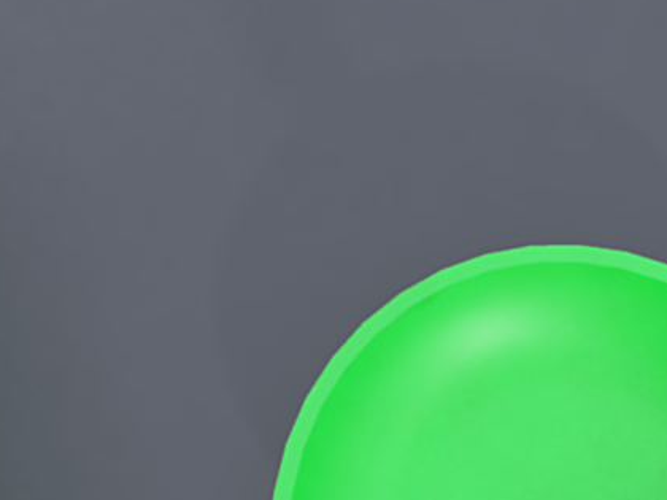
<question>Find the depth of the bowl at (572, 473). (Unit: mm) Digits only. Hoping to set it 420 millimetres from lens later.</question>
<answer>146</answer>
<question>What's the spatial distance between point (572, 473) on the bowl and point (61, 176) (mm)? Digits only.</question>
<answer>131</answer>
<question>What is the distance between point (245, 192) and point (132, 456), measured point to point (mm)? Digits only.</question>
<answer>60</answer>
